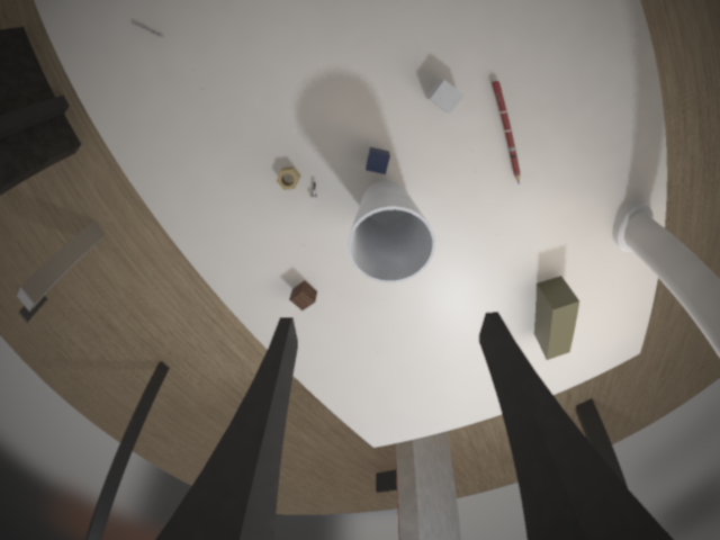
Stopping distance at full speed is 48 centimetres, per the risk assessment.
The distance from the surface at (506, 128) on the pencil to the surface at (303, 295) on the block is 35.7 centimetres.
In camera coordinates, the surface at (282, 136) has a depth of 35.8 centimetres.
